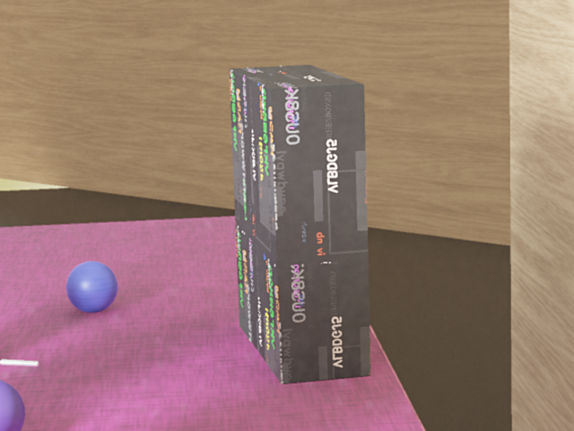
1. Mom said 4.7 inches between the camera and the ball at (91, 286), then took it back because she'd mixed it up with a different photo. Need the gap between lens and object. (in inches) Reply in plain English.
Looks like 45.5 inches.
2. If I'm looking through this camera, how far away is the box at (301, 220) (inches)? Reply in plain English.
It's roughly 37.8 inches from the lens.
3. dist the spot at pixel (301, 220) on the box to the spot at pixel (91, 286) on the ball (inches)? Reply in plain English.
Looks like 10.1 inches.
